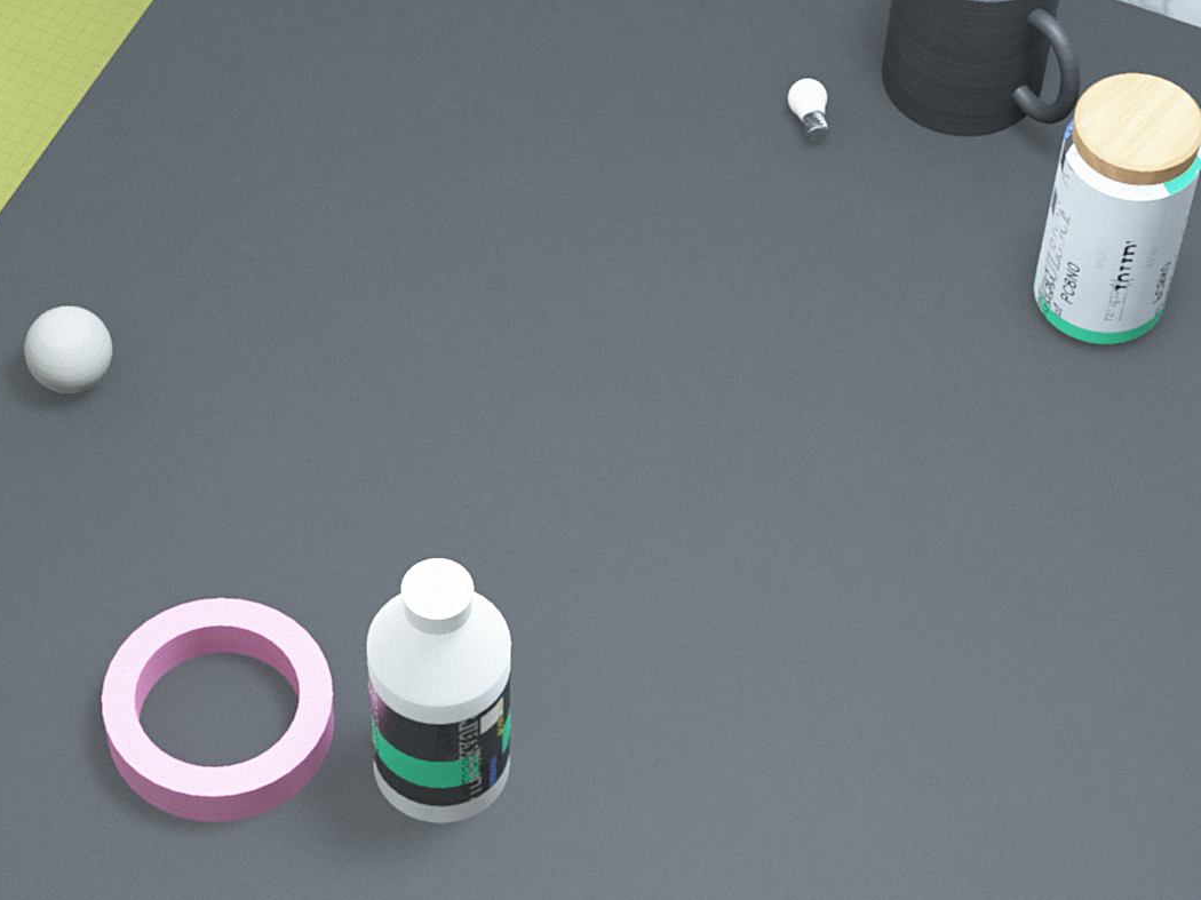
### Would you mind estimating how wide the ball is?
0.04 m

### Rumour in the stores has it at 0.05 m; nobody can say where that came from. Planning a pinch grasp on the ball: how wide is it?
0.04 m

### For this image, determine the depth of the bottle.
1.48 m

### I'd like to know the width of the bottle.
0.06 m

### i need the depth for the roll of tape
1.61 m

